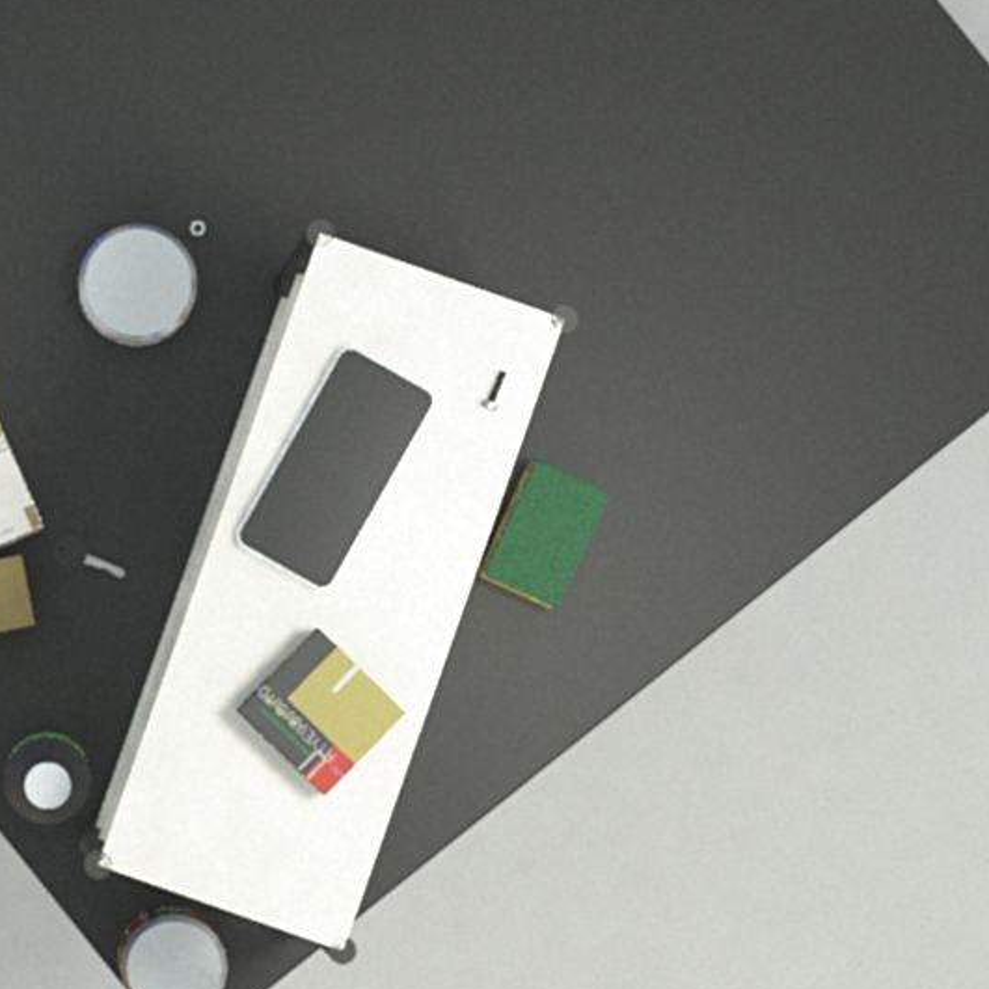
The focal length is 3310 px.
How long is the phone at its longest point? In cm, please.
roughly 15 cm

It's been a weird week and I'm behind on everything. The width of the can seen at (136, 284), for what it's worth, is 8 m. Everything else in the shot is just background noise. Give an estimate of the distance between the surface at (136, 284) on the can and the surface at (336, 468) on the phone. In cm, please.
roughly 34 cm

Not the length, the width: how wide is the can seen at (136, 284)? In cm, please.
8 m can't be right. It looks like about 8 cm.

